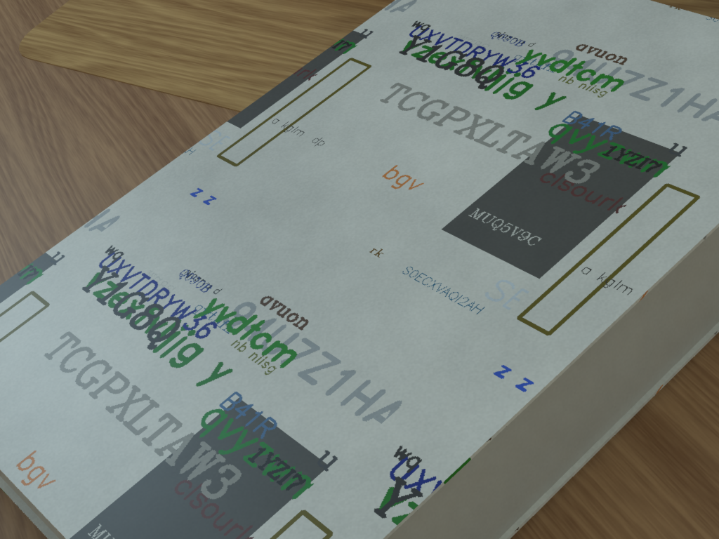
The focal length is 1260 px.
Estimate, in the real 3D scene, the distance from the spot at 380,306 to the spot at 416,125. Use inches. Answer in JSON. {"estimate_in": 2.9}
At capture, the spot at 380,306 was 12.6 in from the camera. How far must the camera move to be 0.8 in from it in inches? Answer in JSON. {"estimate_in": 11.8}
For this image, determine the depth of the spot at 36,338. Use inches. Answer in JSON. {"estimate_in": 13.7}
